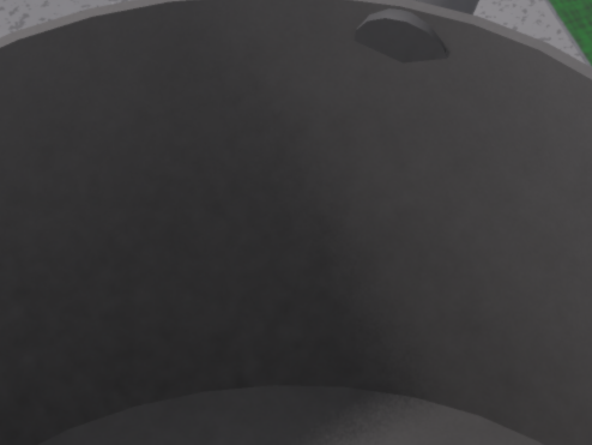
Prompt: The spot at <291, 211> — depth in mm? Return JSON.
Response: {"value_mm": 958}

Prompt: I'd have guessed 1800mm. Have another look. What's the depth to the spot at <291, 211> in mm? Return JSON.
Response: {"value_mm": 958}

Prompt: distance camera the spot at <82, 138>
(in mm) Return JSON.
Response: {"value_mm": 936}

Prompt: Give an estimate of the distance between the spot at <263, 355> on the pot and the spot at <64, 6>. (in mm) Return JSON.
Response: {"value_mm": 163}

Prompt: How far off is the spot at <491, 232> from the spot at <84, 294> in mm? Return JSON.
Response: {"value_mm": 94}

